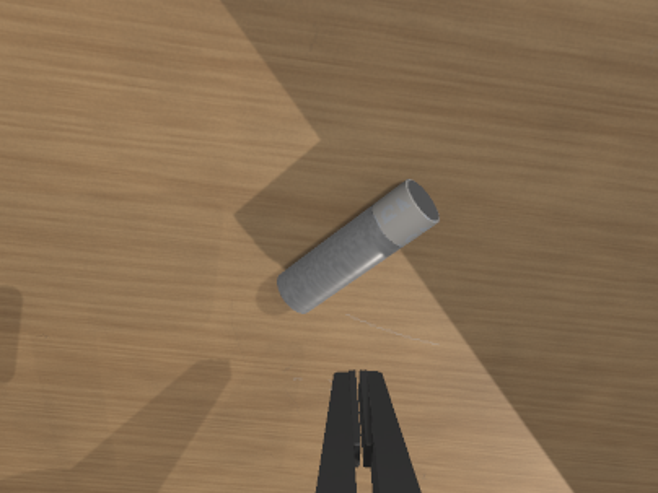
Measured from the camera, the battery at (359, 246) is 18.5cm away.
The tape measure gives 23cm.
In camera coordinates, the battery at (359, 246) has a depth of 23cm.
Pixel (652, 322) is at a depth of 28cm.
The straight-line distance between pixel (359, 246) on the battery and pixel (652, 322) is 13.7cm.
